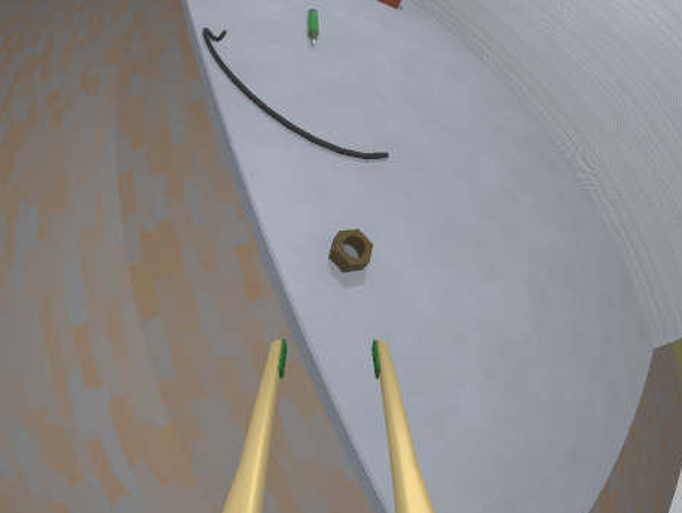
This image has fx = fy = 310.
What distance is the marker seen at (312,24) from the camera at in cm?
34.9 cm
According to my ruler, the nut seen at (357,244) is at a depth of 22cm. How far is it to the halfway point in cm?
11 cm
